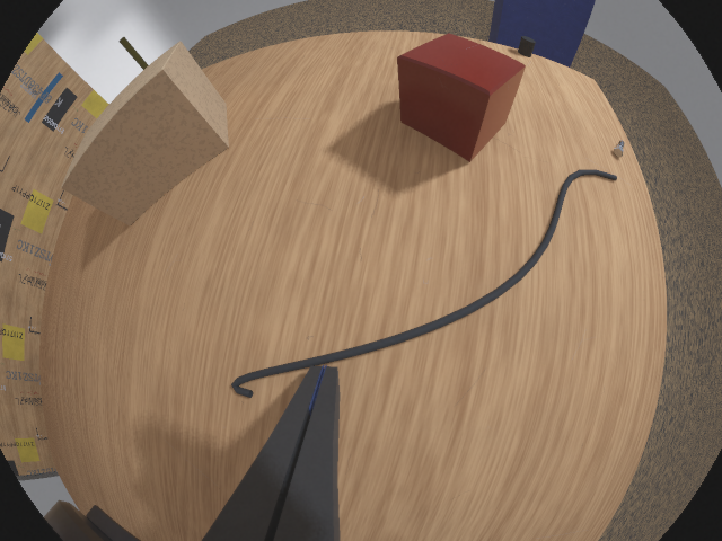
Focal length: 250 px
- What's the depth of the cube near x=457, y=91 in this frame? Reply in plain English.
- The cube near x=457, y=91 sits about 9.6 centimetres away.
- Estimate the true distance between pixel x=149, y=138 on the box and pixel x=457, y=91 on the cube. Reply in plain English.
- Roughly 20.9 centimetres in a straight line.
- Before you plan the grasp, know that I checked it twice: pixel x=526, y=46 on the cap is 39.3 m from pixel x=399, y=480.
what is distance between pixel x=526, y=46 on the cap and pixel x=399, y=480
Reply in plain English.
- It looks closer to 39.3 centimetres, so I'd double-check that 39.3 m.
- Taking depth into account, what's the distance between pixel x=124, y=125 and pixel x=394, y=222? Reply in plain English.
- roughly 20.5 centimetres
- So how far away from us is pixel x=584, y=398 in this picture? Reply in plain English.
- I'd estimate 8.8 centimetres.
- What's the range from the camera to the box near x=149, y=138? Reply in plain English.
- Close to 12.2 centimetres.
